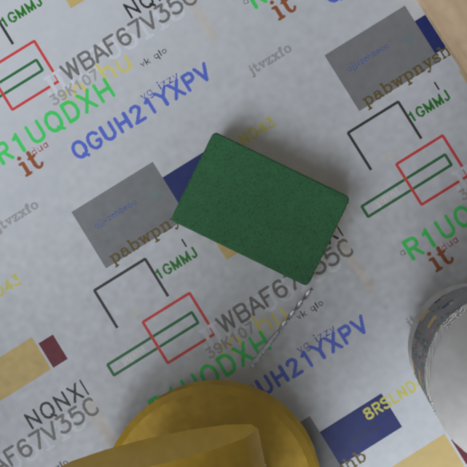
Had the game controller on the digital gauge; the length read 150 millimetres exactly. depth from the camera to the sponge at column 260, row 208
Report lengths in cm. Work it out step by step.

Real span ≈ 8.7 cm
Opposite edges: (192, 175), (328, 241)
Span in the image = √((328 − 192)² + (241 − 175)²) = 151 px
Focal length ≈ 1240 px
Distance = focal length × real span ÷ span in the image = 1240 × 8.7 ÷ 151 = 71.4 cm
